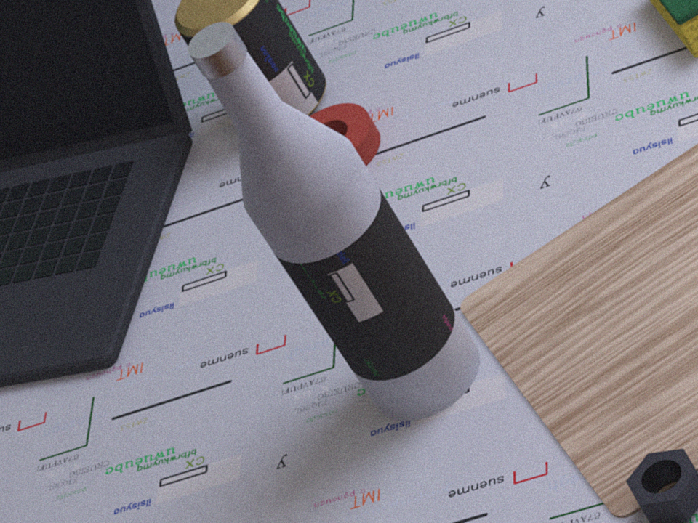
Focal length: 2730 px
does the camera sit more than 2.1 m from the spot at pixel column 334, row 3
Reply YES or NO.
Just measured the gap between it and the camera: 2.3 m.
YES
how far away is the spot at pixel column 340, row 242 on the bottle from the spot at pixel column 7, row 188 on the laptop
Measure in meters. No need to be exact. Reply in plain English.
From the spot at pixel column 7, row 188 on the laptop to the spot at pixel column 340, row 242 on the bottle it is 0.6 m.
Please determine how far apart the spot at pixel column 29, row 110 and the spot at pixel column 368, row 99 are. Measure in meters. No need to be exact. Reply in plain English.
Straight-line distance, the spot at pixel column 29, row 110 to the spot at pixel column 368, row 99: 0.3 m.
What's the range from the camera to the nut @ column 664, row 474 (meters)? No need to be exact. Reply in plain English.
Along the camera's viewing axis, the nut @ column 664, row 474 is 1.7 m out.
